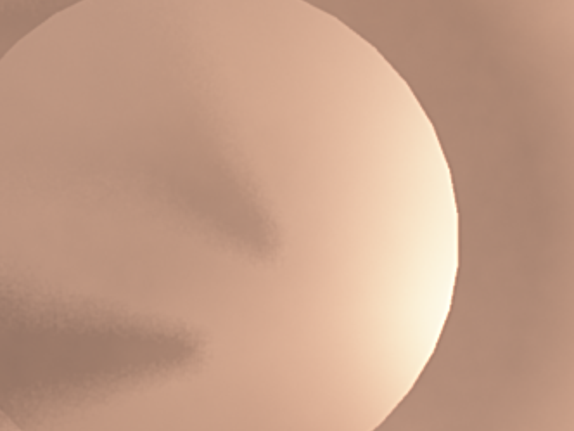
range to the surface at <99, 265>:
204 millimeters
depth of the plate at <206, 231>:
205 millimeters
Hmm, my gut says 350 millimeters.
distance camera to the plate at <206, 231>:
205 millimeters
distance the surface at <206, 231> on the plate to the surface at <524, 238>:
88 millimeters
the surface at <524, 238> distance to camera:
206 millimeters
